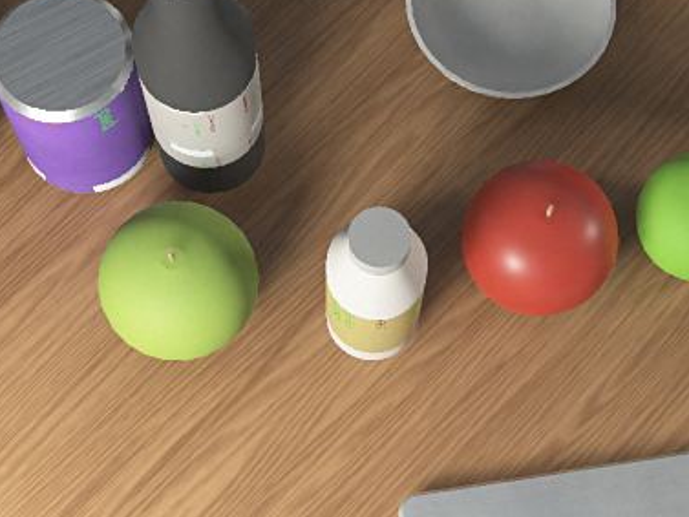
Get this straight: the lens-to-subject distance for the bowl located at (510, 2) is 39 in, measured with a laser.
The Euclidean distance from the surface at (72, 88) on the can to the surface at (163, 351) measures 5.8 in.
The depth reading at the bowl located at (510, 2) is 39 in.
